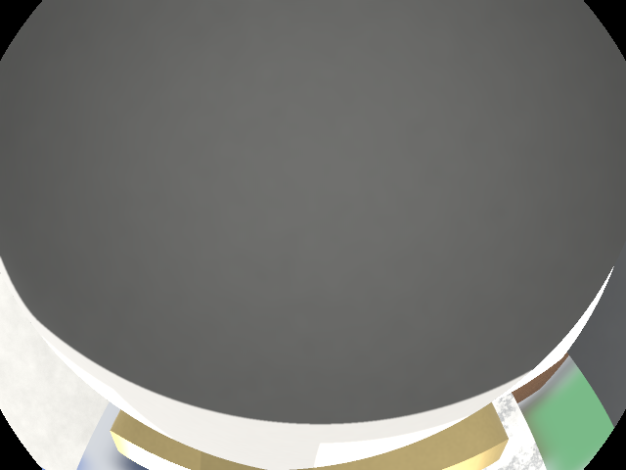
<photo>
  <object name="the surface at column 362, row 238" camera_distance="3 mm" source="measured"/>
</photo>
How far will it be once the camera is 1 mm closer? 2 mm
